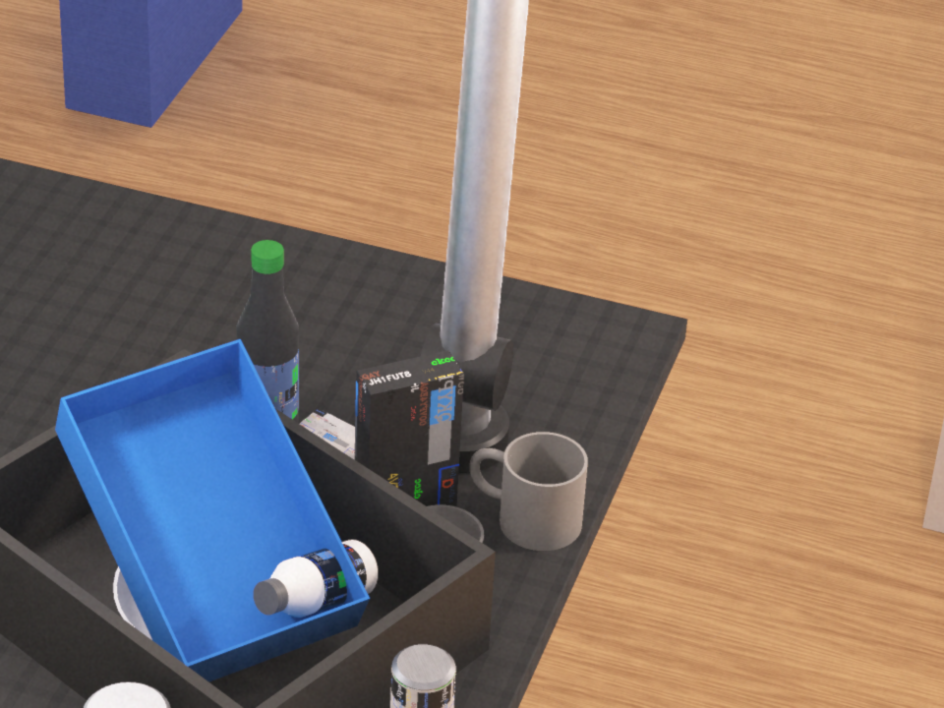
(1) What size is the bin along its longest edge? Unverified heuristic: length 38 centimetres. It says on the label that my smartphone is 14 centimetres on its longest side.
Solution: About 28 centimetres, I think.
